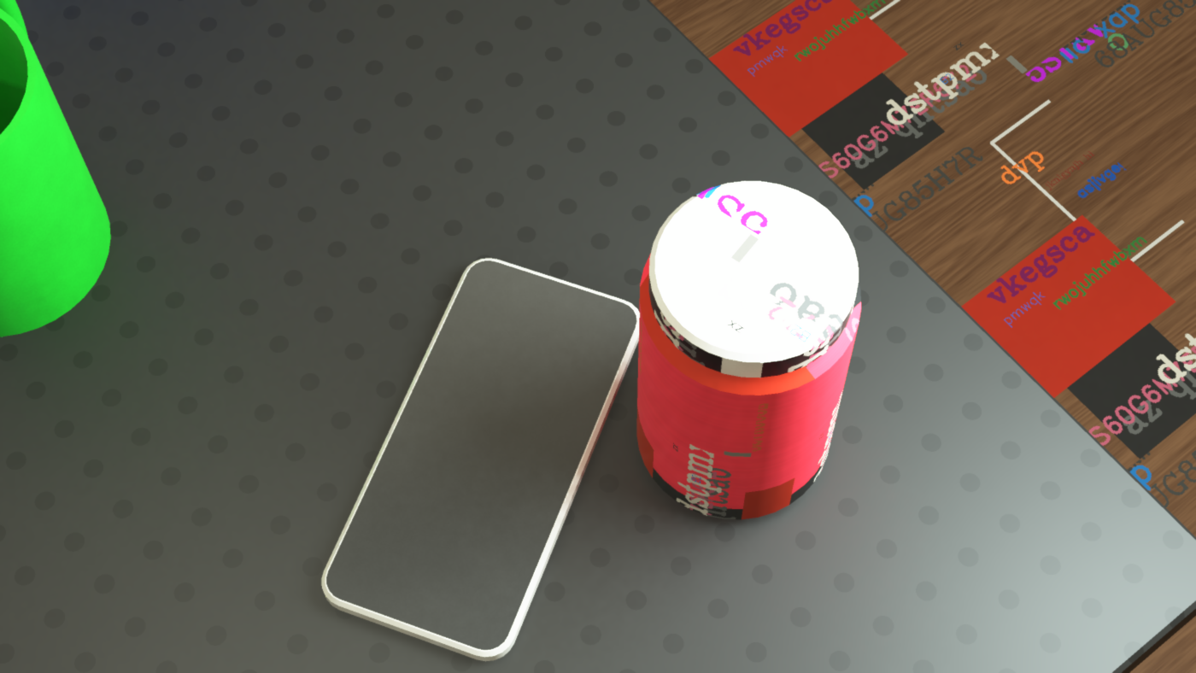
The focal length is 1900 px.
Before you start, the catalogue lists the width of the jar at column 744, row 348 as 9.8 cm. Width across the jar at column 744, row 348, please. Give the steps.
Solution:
Physical span = 9.8 cm (your figure)
There's nothing to calculate: the width is 9.8 cm.
